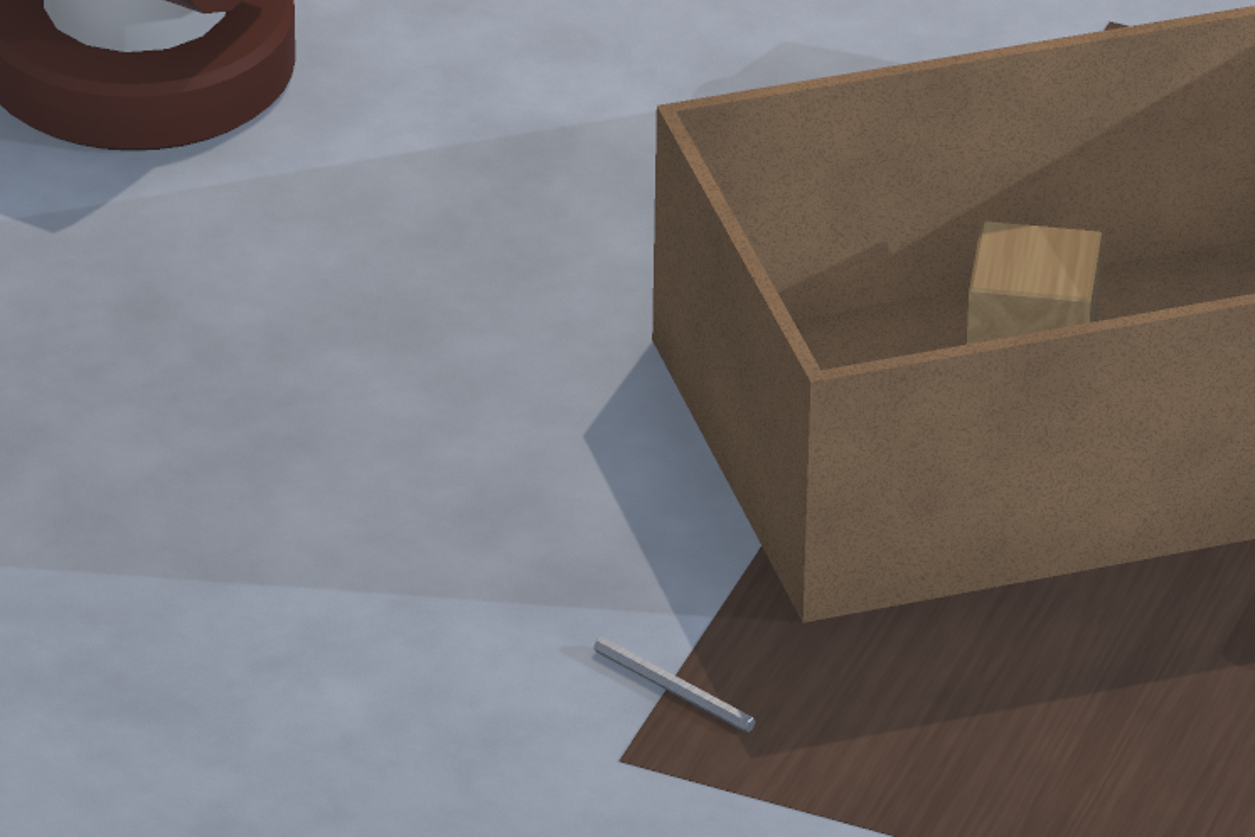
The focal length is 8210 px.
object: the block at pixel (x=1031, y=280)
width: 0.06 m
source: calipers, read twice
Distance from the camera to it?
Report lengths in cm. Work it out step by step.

Actual size ≈ 6.0 cm (from the question)
Edges: (971, 281), (1097, 289)
Size in the image = √((1097 - 971)² + (289 - 281)²) = 126 px
Depth = focal length × actual size / size in the image = 8210 × 6.0 / 126 = 391.0 cm
